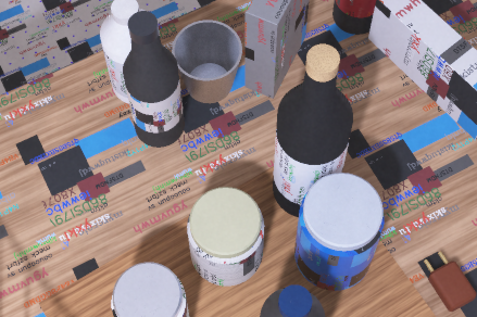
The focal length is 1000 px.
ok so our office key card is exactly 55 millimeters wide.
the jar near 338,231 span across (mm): 83
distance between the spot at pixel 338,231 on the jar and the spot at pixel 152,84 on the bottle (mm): 249
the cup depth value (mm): 1232
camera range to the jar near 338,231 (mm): 984
